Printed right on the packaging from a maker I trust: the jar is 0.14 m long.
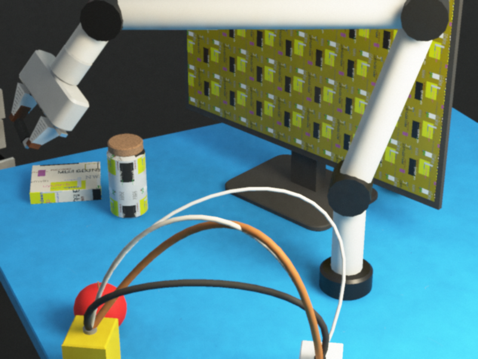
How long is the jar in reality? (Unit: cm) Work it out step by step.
Actual span = 14.0 cm (as stated)
So the length is 14.0 cm.
